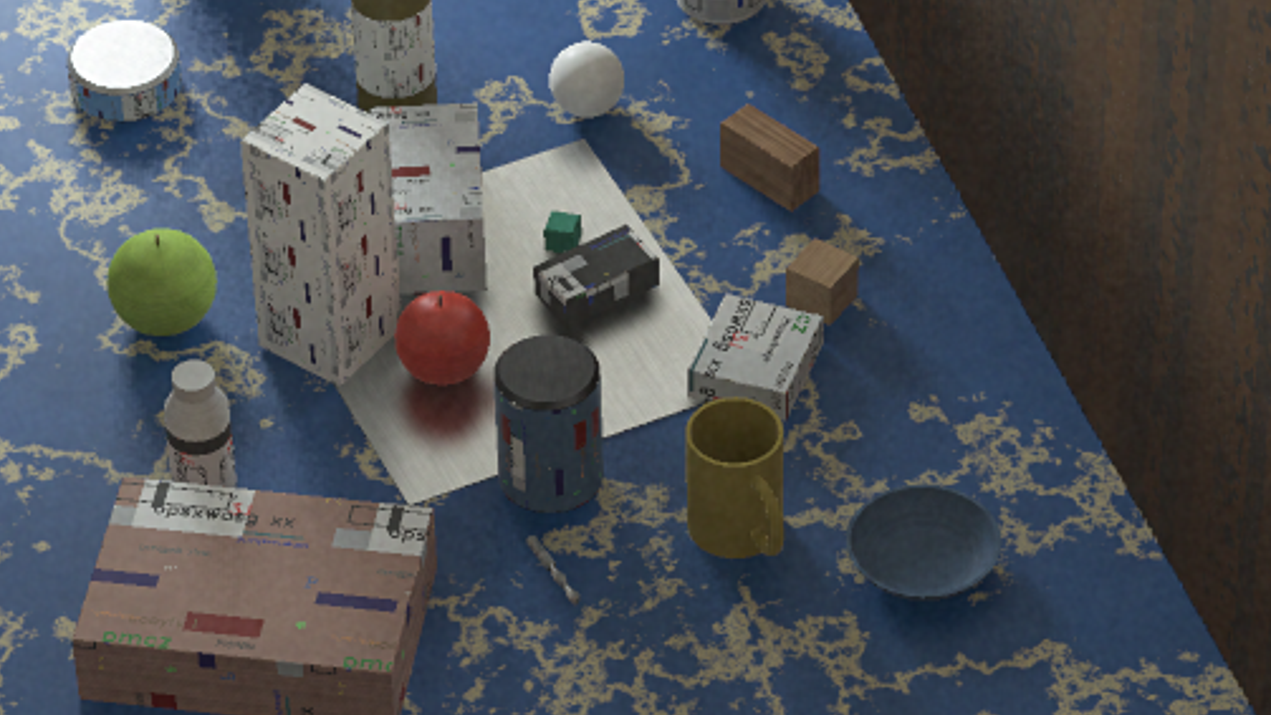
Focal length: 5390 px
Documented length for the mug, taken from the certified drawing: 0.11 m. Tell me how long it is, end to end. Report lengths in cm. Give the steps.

Real size = 11.0 cm (as stated)
There's nothing to calculate: the length is 11.0 cm.
